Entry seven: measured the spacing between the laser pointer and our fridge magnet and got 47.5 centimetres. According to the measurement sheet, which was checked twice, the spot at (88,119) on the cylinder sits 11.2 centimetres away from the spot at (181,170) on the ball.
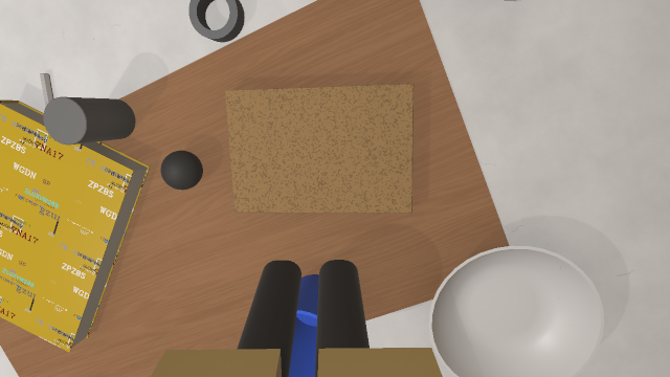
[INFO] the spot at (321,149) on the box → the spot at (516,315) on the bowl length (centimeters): 33.4
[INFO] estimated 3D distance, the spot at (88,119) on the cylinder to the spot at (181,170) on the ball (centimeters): 11.2
